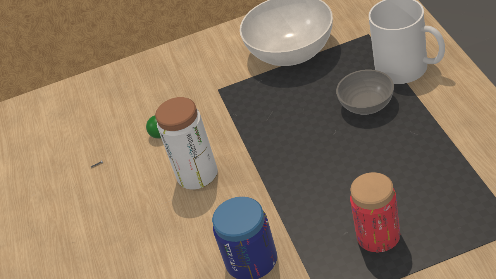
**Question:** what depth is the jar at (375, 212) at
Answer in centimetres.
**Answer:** The range from the camera to the jar at (375, 212) is 112cm.

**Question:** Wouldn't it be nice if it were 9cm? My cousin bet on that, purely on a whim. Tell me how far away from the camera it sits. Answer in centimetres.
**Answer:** Along the camera's viewing axis, the jar at (375, 212) is 112cm out.

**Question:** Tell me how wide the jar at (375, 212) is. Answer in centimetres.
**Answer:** Width-wise, the jar at (375, 212) comes in at 6cm.

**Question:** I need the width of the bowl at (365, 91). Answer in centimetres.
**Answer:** The width across the bowl at (365, 91) works out to 9cm.

